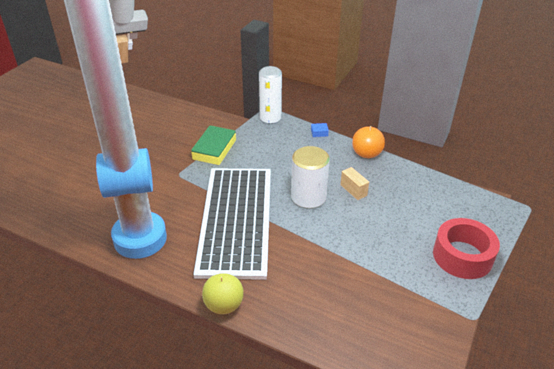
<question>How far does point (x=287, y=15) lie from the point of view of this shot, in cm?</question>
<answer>279.7</answer>
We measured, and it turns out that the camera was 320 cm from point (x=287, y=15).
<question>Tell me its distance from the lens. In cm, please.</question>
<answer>320</answer>
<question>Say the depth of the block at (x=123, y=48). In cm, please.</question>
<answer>129.9</answer>
